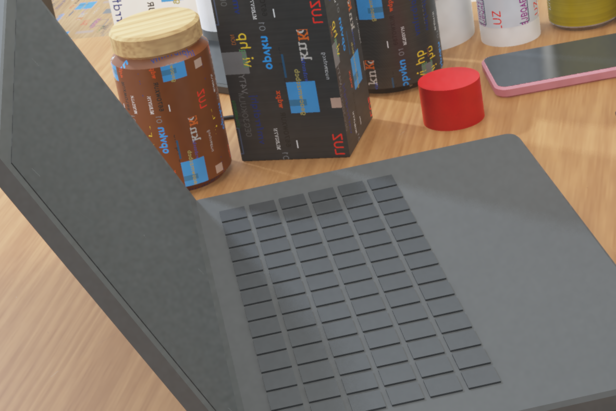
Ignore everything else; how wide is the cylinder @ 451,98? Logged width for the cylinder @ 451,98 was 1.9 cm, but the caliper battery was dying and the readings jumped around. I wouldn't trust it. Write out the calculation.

Distance ≈ 110.3 cm
Edge pixels: (420, 103), (481, 94)
Apparent span = √((481 − 420)² + (103 − 94)²) = 62 px
Focal length ≈ 1630 px
Physical span = distance × apparent span ÷ focal length = 110.3 × 62 ÷ 1630 = 4.2 cm
